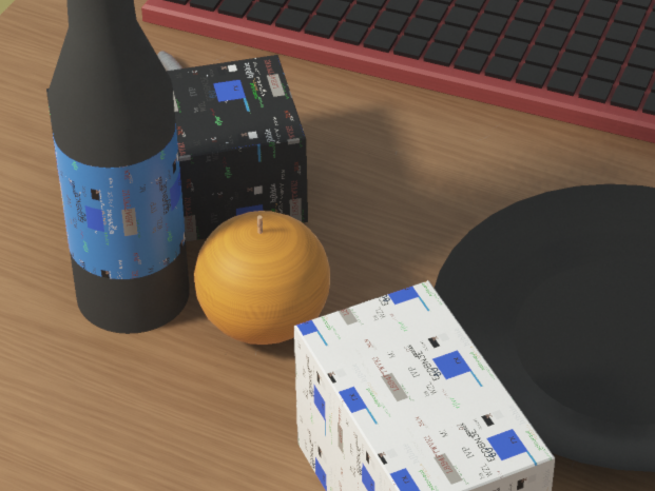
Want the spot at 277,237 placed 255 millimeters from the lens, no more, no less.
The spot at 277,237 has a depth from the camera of 961 millimeters.
